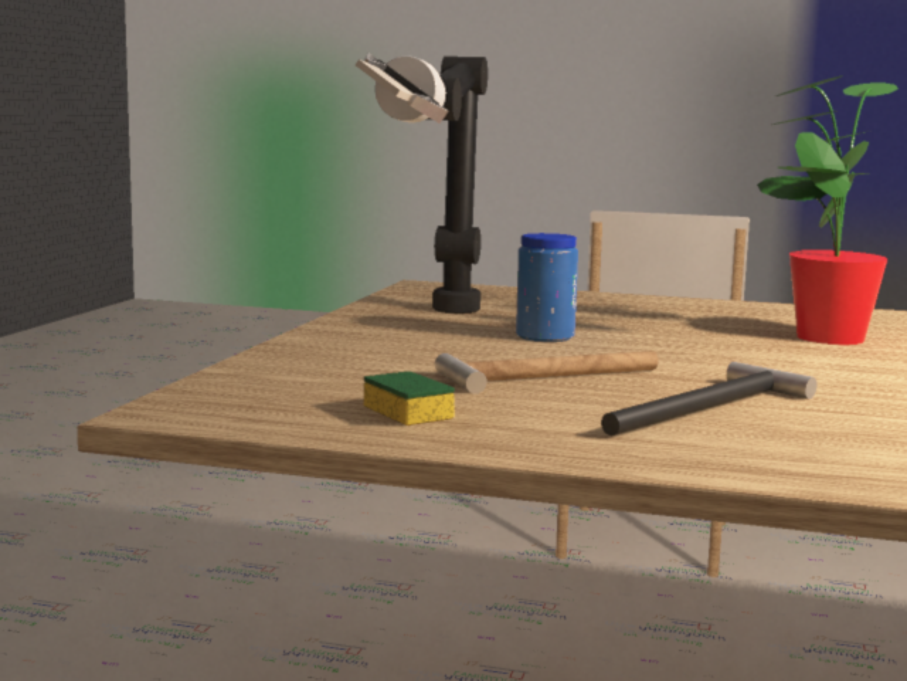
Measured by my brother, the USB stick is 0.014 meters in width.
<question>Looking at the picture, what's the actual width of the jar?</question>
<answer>0.08 meters</answer>
